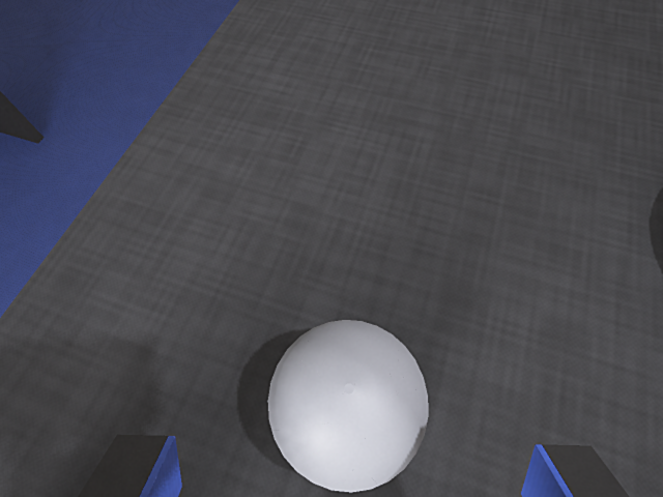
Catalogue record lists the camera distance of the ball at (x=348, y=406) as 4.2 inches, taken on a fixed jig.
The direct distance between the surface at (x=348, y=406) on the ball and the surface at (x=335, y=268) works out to 3.3 inches.
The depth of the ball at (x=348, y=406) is 4.2 inches.
